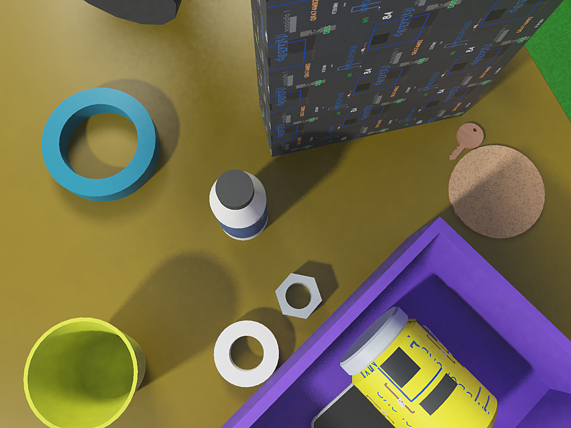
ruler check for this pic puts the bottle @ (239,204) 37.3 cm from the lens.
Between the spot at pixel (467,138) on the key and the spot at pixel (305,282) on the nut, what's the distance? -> 18.3 cm
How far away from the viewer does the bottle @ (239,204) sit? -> 37.3 cm
